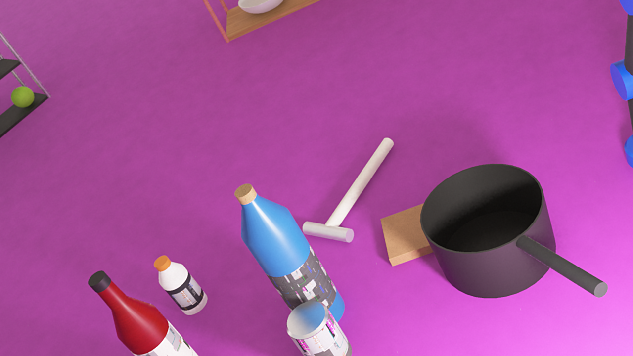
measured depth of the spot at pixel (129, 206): 177.4 cm
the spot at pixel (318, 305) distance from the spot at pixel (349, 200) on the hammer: 34.9 cm
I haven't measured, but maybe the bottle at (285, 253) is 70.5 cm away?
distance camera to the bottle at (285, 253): 108.2 cm
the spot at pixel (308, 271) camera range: 112.2 cm
